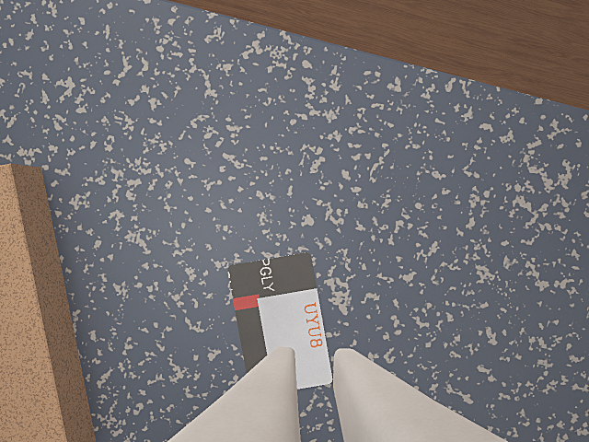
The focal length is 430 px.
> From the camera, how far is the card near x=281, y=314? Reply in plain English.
Depth: 277 mm.
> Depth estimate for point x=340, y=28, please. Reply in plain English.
993 mm from the camera.
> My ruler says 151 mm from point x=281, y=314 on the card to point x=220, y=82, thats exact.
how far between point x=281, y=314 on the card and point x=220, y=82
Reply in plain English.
Straight line: 151 mm.
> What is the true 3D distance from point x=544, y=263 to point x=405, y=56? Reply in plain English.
I get 827 mm.
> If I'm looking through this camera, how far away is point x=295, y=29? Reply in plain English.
It's 992 mm away.
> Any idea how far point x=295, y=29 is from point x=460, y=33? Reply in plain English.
Straight line: 374 mm.
